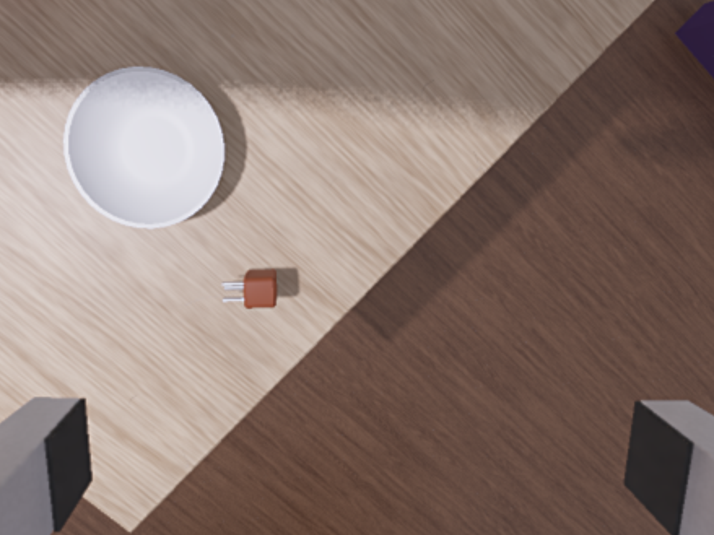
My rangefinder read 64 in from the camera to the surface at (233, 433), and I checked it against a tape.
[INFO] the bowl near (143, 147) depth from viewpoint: 16 in
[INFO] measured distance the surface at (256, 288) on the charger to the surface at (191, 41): 9 in
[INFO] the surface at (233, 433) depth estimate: 64 in
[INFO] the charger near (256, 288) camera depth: 17 in
